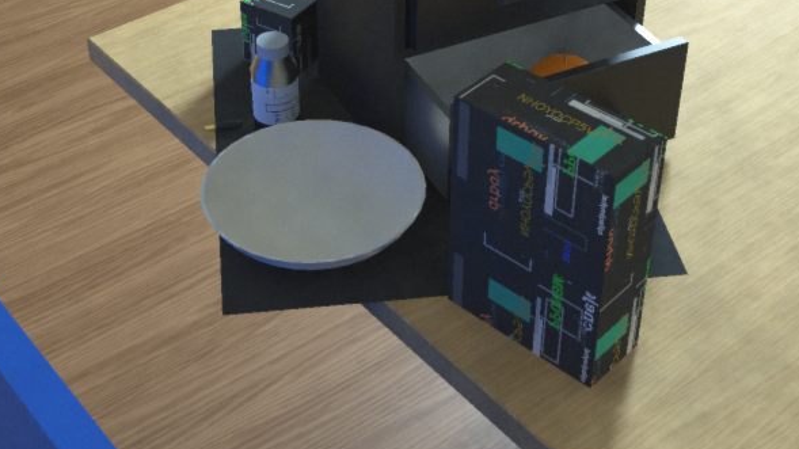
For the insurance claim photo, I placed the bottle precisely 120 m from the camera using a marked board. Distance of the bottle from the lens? Roughly 124 cm. The 120 m figure must have the wrong number or unit.
